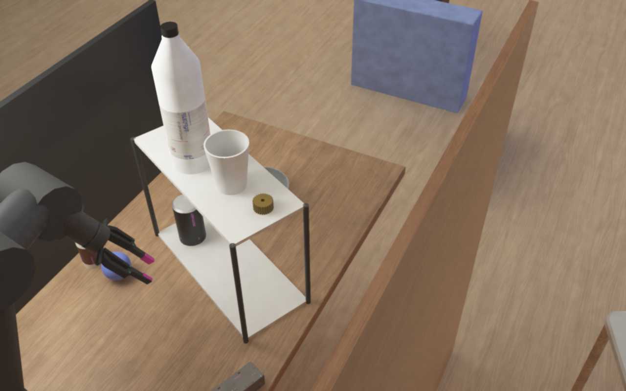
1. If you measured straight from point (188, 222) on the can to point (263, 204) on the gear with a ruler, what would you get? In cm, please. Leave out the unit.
35.3
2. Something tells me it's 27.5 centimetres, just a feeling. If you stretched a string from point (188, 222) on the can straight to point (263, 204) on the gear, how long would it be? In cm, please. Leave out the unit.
35.3
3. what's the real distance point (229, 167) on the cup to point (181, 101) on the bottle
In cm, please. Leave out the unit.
15
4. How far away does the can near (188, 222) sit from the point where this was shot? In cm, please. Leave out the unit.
151.4
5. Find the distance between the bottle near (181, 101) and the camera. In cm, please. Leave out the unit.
119.7
